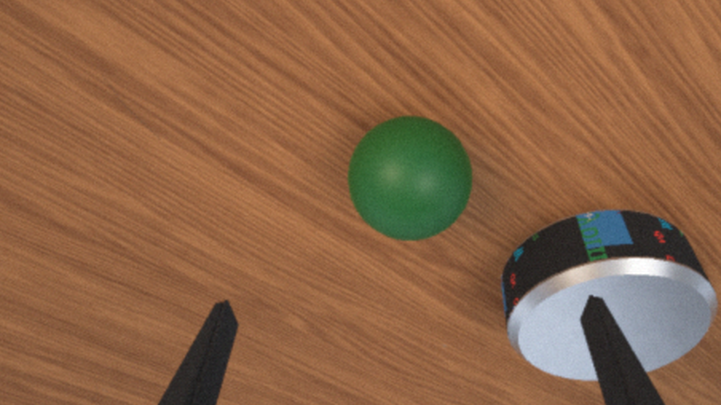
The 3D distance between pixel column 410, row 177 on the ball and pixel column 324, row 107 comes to 50 mm.
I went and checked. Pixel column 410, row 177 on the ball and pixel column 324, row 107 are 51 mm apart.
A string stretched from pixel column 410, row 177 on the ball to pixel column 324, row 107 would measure 51 mm.
